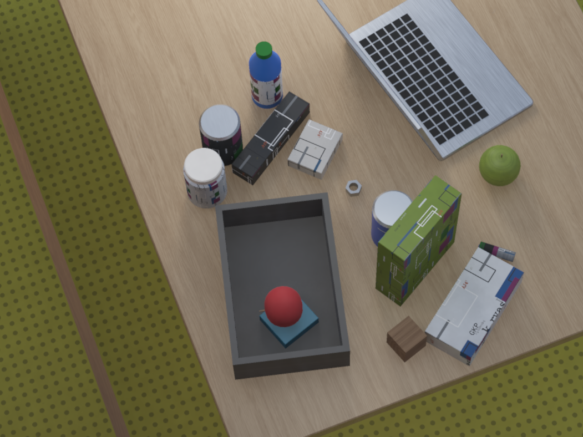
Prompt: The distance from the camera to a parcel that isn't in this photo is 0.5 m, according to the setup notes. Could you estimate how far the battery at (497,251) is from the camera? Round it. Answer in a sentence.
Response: The battery at (497,251) sits about 3 m away.

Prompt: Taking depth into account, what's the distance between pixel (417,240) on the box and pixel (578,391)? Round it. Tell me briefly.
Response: Estimated: 1 m.

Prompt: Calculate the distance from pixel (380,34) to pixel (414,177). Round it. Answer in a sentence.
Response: My estimate is 0.3 m.

